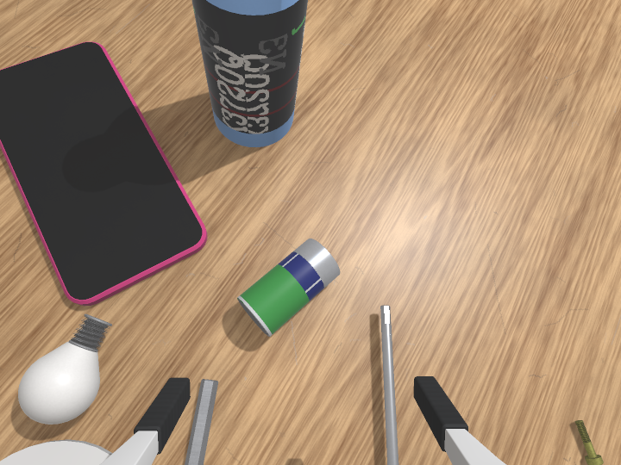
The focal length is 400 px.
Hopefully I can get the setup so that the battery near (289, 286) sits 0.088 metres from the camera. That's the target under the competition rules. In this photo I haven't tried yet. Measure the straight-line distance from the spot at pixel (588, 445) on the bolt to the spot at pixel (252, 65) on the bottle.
0.257 metres

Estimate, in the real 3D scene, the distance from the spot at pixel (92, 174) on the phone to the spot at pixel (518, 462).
0.277 metres

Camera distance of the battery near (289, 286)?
0.198 metres

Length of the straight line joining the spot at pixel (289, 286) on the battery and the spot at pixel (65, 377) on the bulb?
0.104 metres

